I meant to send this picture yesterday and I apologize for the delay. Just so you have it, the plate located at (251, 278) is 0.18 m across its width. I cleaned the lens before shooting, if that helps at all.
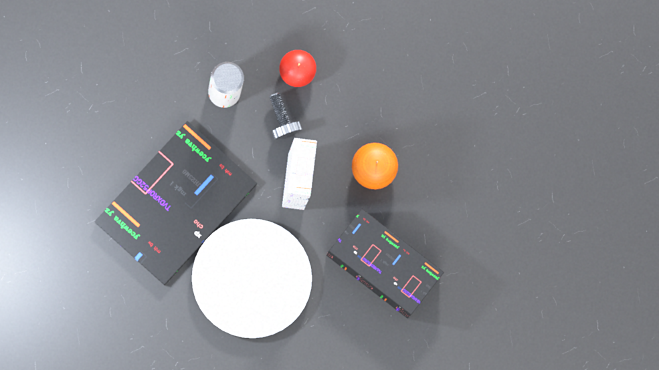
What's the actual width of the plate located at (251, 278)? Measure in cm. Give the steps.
Real span ≈ 18.0 cm (from the question)
So the width is 18.0 cm.
